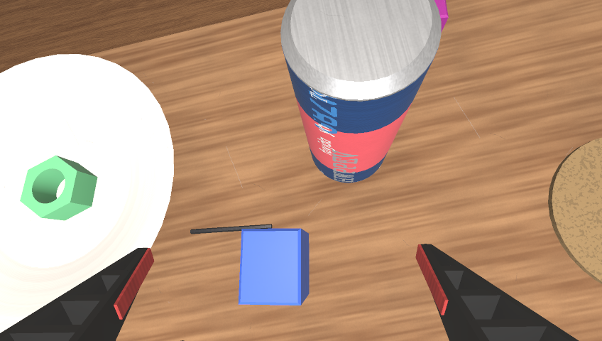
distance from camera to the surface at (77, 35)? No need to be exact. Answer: about 51 inches
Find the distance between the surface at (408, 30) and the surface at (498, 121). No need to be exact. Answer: about 6 inches
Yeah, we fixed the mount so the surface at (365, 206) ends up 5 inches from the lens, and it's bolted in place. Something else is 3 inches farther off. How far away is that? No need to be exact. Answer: 8 inches
